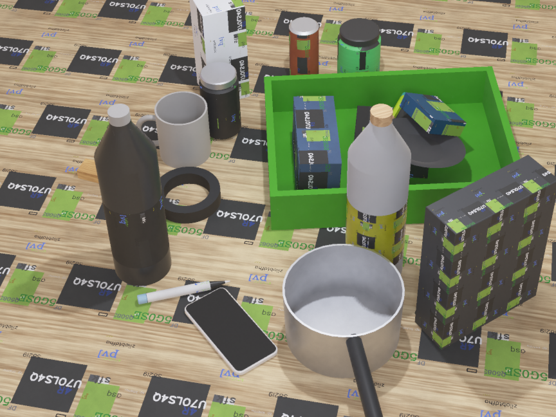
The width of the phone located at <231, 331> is 0.07 m.
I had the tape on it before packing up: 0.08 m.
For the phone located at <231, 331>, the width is 0.08 m.
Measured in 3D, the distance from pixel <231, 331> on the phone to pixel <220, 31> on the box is 0.6 m.
